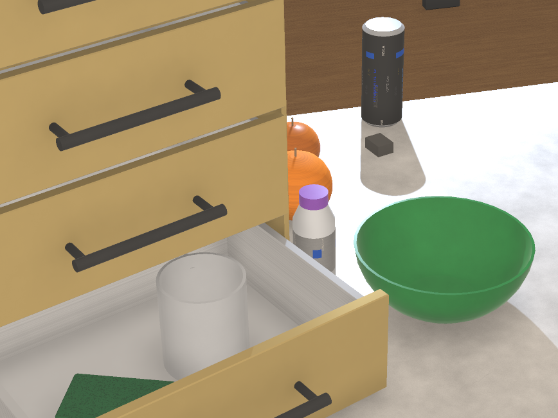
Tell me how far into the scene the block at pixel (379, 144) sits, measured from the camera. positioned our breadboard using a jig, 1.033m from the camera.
1.55m

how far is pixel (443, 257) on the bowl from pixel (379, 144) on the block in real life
0.255m

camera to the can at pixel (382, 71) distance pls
1.573m

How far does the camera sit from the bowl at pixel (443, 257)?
1.337m

